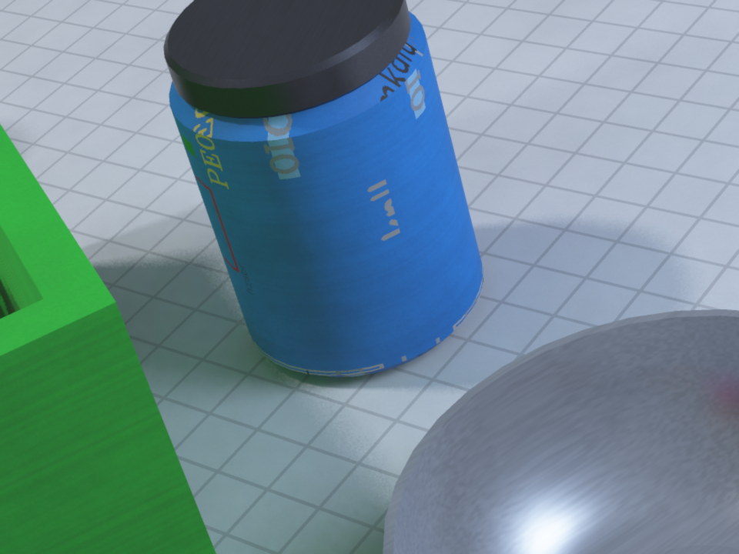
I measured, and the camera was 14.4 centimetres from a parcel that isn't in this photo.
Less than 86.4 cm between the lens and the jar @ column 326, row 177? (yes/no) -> Yes.
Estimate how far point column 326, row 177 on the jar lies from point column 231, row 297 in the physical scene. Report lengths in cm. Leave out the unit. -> 12.6
